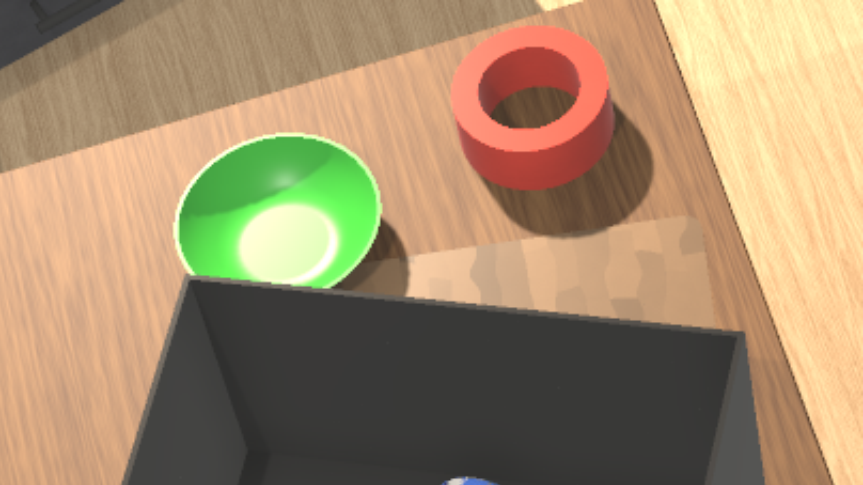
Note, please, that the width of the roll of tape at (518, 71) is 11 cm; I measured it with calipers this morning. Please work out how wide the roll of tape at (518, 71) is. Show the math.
Actual span ~ 11.0 cm (from the question)
No estimate is needed, so the answer is 11.0 cm.
